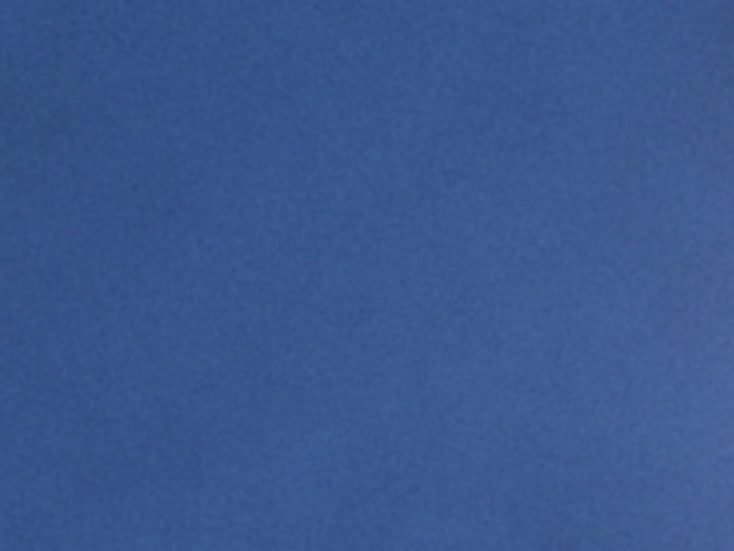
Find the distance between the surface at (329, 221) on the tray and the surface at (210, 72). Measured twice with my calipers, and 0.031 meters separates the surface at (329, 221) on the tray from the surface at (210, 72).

0.031 meters

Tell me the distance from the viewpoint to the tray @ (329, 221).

about 0.224 meters

